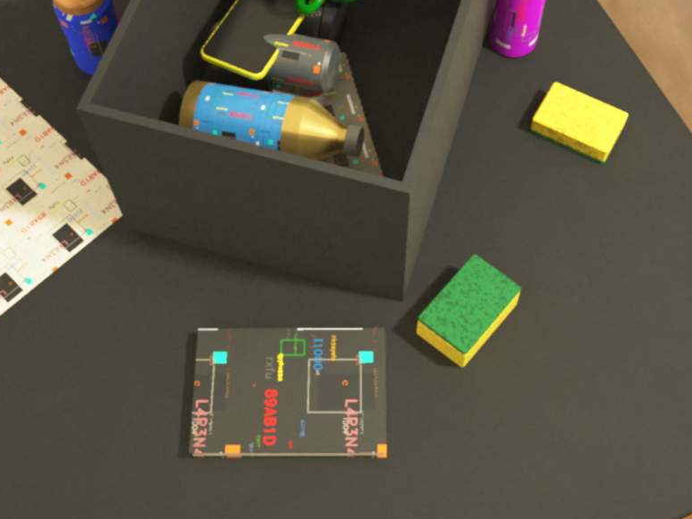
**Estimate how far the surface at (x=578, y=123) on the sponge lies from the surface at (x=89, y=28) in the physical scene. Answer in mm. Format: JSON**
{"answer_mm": 530}

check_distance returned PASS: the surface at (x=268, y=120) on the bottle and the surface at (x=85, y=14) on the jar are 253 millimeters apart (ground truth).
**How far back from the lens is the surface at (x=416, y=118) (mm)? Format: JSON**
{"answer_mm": 1240}

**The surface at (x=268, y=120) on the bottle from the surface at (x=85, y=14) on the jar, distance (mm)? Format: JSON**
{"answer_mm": 253}

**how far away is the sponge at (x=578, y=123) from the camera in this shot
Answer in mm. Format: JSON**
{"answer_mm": 1201}

